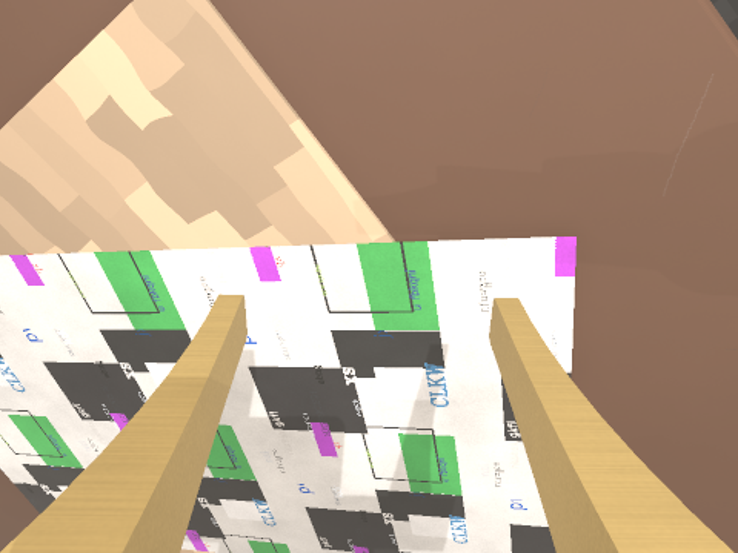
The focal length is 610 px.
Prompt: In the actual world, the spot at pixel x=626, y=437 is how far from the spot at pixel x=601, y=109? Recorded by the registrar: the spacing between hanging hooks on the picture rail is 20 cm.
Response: approximately 13 cm

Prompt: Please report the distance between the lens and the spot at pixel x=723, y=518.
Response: approximately 24.5 cm

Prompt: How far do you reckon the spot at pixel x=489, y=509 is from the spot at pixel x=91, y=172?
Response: approximately 21.1 cm

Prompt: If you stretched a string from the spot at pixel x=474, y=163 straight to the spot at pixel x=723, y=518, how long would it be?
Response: approximately 18.7 cm

